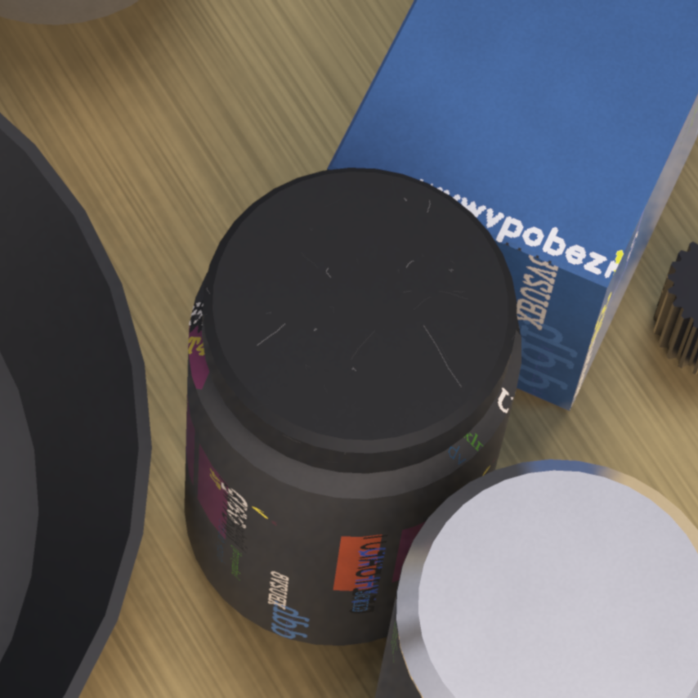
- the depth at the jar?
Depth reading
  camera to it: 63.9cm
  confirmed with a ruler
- 63.9cm.
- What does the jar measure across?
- Around 6.8cm.
